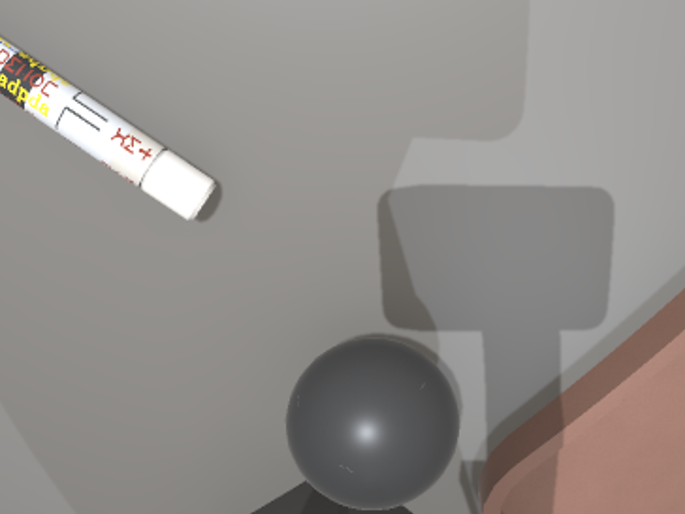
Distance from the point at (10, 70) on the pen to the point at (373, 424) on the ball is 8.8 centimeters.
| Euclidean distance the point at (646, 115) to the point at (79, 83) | 10.3 centimeters |
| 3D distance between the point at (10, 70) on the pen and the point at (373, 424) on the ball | 8.8 centimeters |
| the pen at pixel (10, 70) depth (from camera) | 10.4 centimeters |
